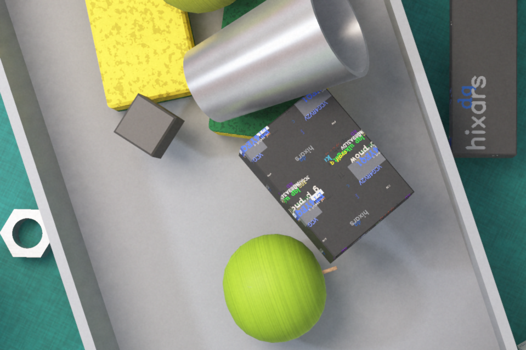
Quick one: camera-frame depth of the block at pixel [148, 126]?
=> Approximately 36.4 in
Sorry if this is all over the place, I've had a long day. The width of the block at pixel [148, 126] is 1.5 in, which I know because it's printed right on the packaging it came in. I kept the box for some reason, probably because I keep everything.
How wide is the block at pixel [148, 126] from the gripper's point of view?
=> 1.5 in
